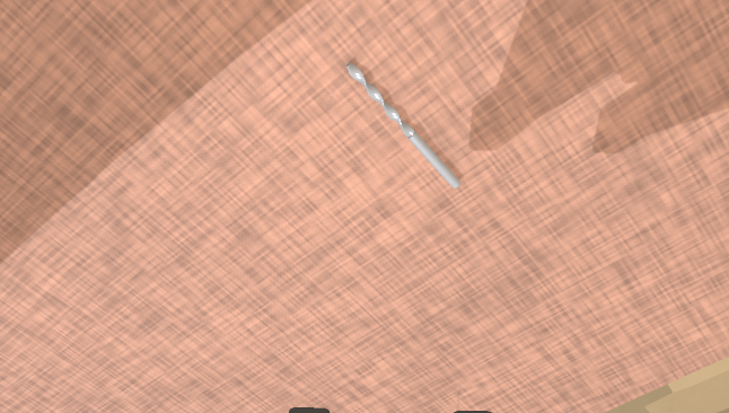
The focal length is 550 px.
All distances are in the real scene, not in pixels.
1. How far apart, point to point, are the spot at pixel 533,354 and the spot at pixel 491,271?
Straight line: 4.7 centimeters.
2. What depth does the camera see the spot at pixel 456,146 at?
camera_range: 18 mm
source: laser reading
18 mm can't be right. It looks like about 17.8 centimeters.
